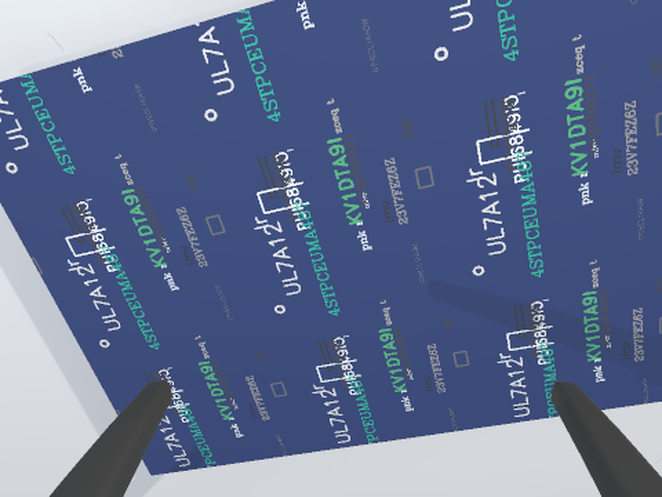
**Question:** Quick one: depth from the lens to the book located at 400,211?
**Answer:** It's about 17 centimetres away.

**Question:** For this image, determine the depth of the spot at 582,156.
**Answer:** It's roughly 16 centimetres from the lens.

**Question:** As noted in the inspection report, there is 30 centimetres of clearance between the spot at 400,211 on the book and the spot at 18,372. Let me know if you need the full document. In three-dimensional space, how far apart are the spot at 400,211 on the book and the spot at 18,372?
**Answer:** I get 30 centimetres.

